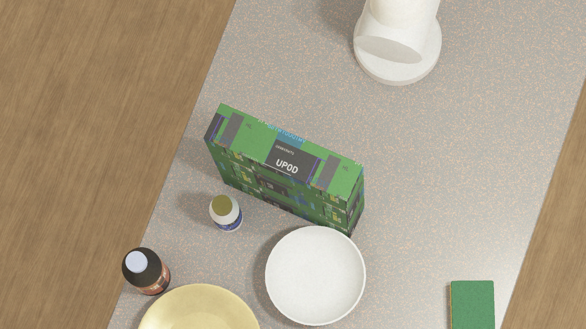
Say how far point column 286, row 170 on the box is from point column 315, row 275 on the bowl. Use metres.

0.31 m.

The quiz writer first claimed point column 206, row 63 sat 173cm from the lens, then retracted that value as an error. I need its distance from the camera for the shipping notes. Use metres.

3.28 m.

